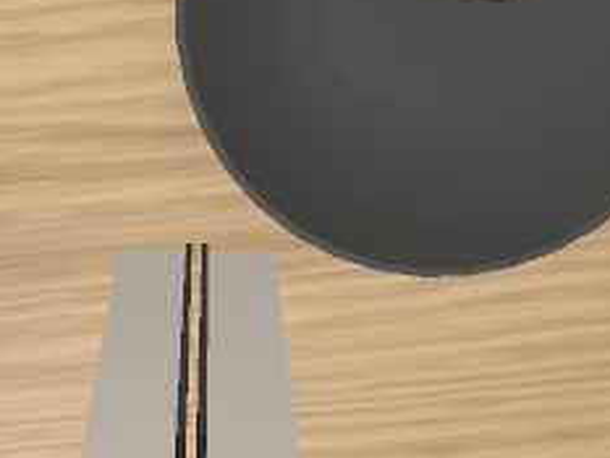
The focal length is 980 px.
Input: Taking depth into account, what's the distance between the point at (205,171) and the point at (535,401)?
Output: 6.4 inches
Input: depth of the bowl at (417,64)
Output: 14.3 inches
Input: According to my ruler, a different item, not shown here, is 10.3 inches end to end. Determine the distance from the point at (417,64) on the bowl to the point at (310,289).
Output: 3.8 inches
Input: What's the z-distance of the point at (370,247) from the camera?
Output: 13.4 inches
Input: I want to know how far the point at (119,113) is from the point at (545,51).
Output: 6.3 inches
